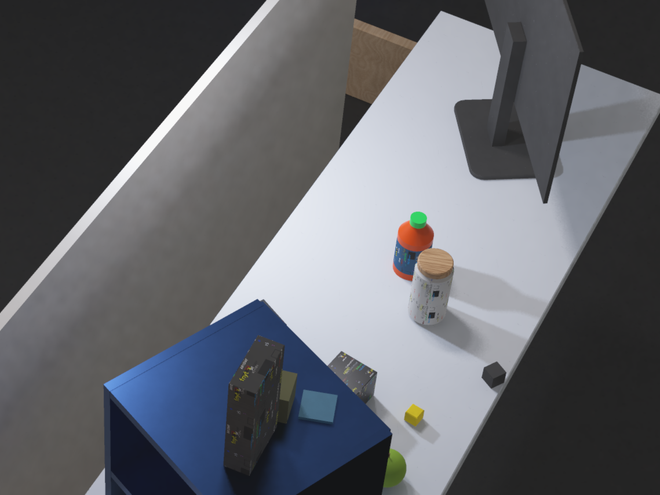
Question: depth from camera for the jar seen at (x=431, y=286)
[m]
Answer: approx. 3.17 m

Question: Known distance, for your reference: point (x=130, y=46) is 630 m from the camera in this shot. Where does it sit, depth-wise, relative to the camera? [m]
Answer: I think there's been a mix-up: it looks like 5.07 m, not 630 m.

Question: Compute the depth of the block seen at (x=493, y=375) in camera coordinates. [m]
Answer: approx. 3.15 m

